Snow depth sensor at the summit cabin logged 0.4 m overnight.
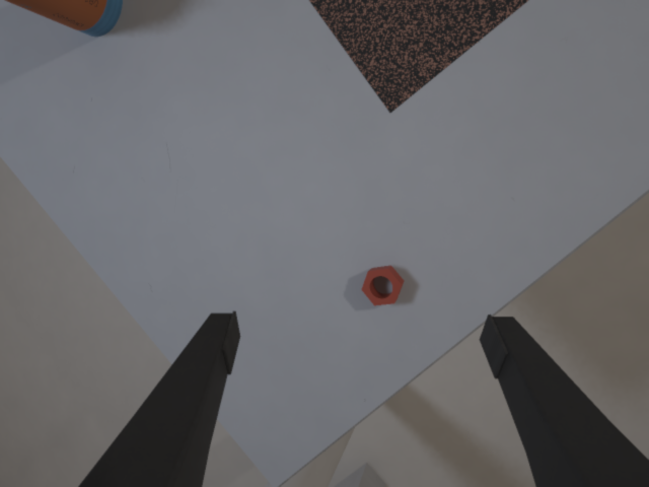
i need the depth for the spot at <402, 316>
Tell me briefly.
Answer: Looks like 0.287 m.
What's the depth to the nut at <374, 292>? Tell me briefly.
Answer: It's about 0.284 m away.
